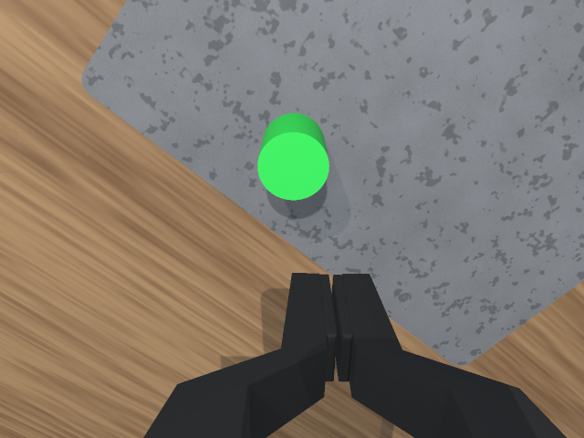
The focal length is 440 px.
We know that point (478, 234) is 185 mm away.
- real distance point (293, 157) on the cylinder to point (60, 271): 122 mm
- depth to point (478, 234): 185 mm
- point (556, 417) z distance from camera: 233 mm
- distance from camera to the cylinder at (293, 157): 143 mm
